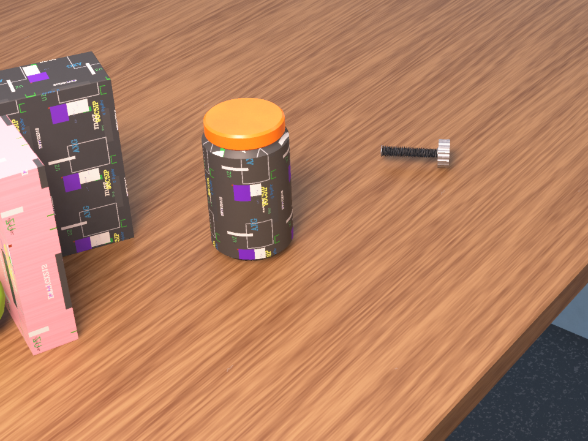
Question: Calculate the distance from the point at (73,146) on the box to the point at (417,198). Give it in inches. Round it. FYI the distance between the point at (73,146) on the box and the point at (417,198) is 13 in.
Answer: 13 in.

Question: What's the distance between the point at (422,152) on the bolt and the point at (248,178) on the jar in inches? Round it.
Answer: Around 9 in.

